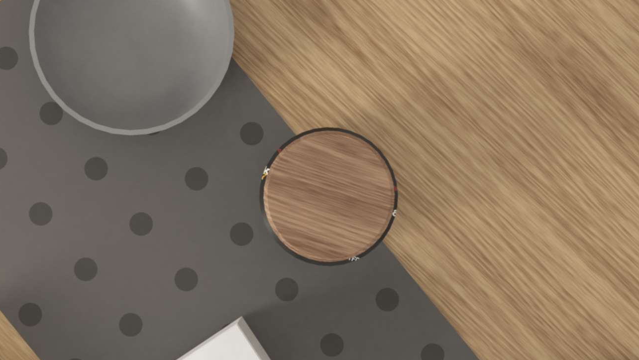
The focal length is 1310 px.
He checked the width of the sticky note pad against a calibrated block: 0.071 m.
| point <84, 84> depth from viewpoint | 0.788 m. |
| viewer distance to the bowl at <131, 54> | 0.795 m. |
